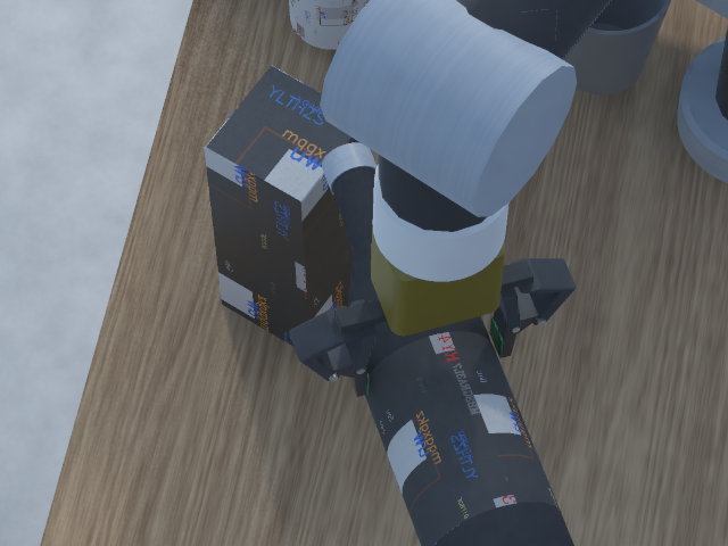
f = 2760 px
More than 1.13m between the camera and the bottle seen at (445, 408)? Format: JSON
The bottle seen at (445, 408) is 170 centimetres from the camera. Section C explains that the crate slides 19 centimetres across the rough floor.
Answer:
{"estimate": true}
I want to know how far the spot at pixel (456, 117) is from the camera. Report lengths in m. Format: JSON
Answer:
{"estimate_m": 1.47}
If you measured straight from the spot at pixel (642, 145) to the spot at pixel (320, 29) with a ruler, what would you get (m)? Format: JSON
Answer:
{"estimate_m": 0.27}
